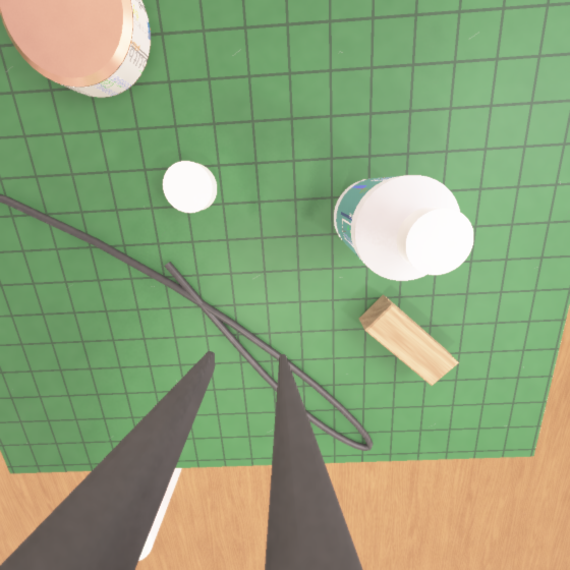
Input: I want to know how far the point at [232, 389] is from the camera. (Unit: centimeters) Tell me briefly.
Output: It's roughly 31.9 centimeters from the lens.
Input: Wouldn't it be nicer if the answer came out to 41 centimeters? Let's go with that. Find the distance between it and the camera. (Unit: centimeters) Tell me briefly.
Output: It's 31.9 centimeters away.
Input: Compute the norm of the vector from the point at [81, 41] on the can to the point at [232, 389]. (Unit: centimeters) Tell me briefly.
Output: Roughly 29.8 centimeters in a straight line.
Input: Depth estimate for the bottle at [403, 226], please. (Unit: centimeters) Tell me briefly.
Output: Around 14.7 centimeters.
